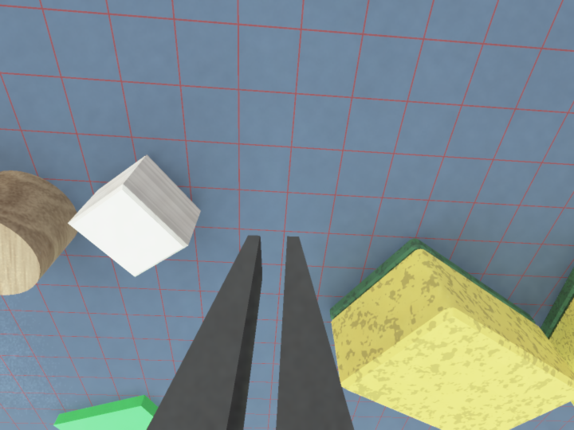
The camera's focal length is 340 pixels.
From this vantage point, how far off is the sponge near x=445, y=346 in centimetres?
12.1 centimeters
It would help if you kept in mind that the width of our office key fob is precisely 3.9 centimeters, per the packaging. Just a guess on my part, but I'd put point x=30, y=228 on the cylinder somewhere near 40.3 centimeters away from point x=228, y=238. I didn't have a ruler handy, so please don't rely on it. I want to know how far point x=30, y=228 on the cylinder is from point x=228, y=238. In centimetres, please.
6.7 centimeters
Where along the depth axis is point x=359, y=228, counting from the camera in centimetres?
14.1 centimeters
